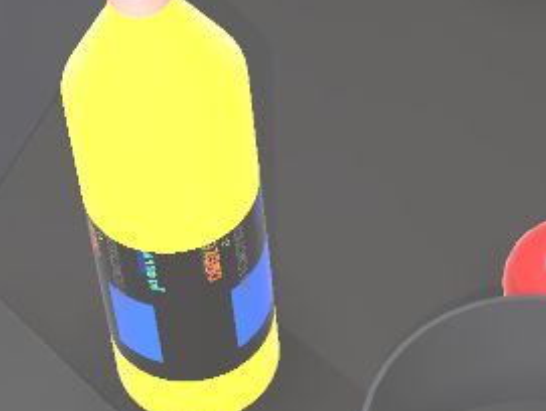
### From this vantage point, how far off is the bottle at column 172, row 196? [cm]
122

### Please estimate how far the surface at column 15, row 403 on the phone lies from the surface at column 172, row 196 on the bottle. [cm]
22

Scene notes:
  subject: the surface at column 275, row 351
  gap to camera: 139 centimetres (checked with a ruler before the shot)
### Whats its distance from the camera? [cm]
139

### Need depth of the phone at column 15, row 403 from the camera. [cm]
139

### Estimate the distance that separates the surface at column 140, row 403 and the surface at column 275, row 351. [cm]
8

